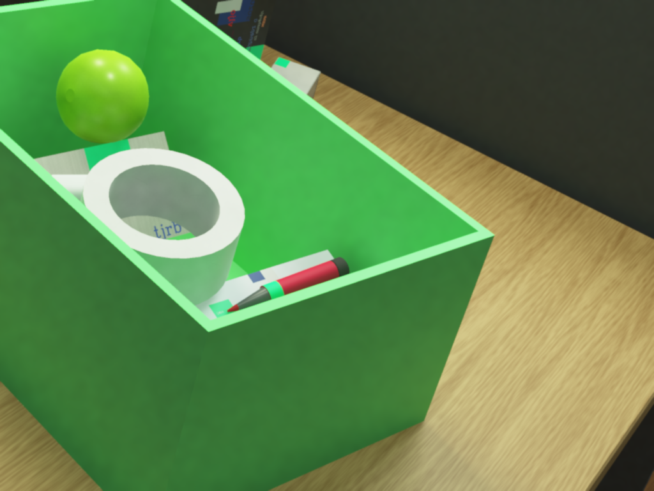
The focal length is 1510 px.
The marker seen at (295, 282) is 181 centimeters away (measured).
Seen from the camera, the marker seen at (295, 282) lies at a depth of 181 centimeters.
